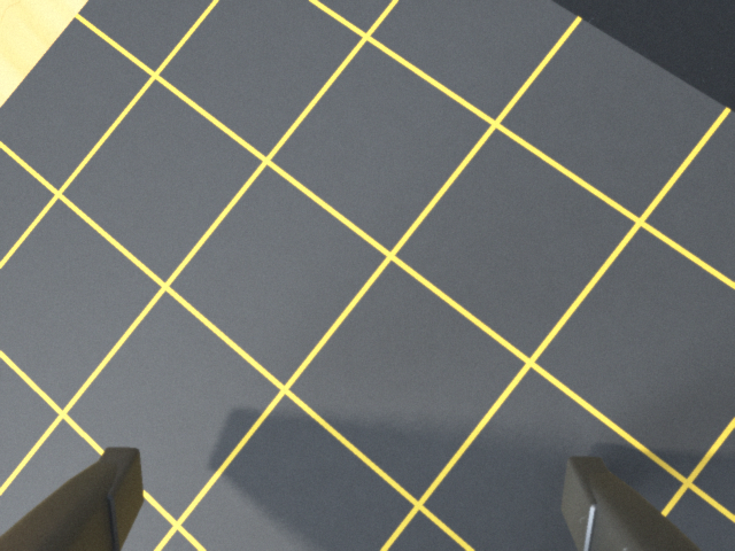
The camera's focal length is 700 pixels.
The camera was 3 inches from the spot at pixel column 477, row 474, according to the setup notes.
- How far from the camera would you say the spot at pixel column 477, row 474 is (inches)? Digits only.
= 3
